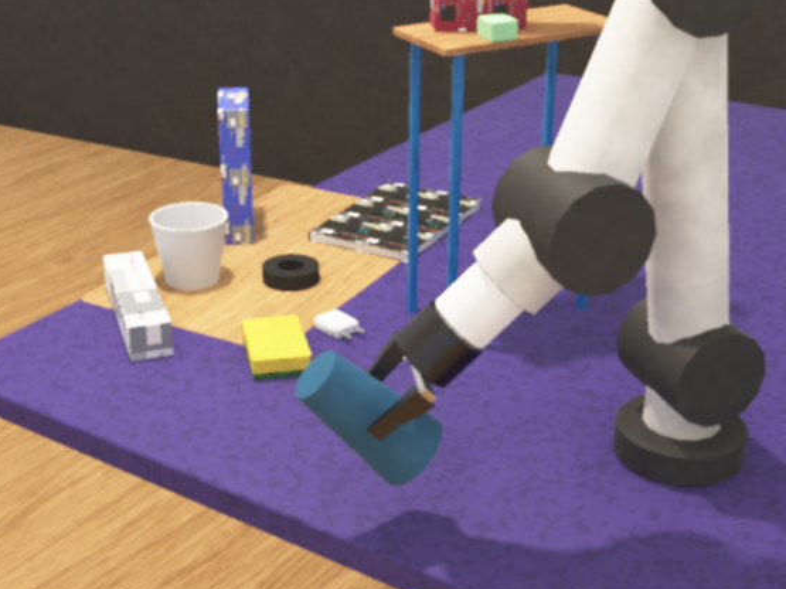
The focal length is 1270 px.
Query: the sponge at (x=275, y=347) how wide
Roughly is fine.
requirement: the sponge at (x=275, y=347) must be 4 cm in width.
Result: about 6 cm
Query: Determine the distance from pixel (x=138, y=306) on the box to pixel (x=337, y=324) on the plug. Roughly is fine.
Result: about 21 cm
